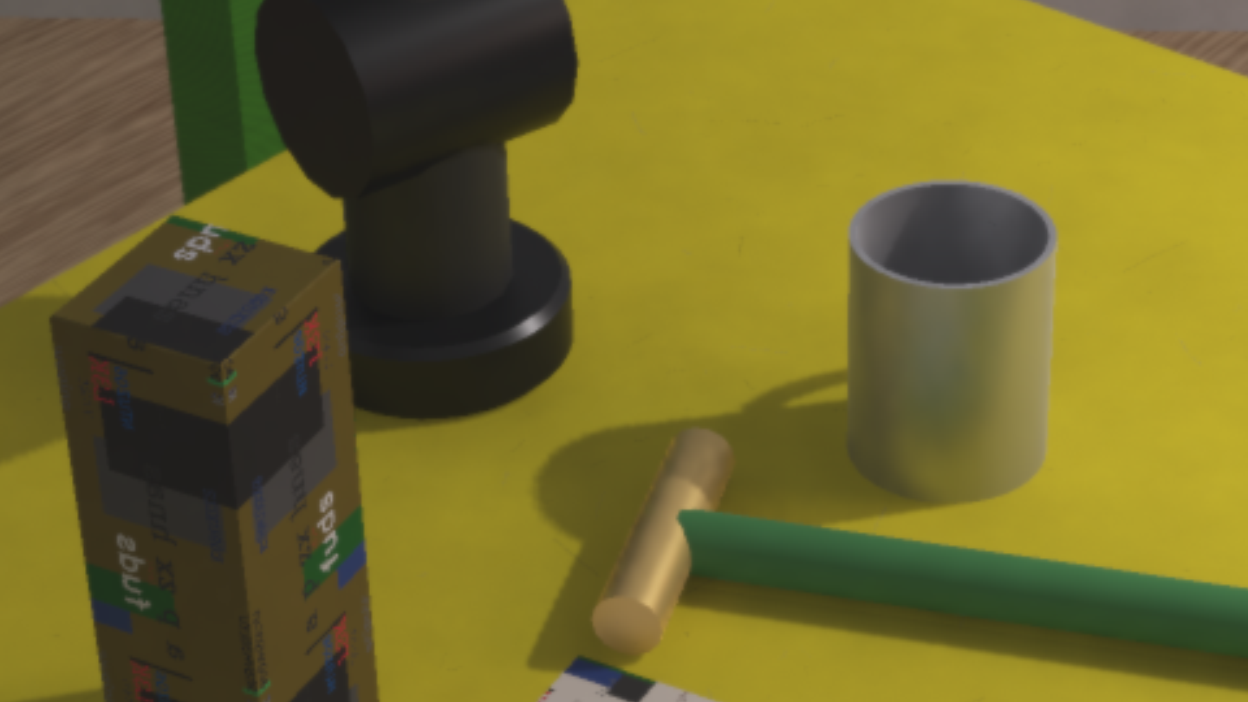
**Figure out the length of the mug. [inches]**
5 in

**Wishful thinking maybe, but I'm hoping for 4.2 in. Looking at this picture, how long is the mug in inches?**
5 in

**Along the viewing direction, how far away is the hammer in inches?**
48.3 in

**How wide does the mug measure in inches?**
3 in

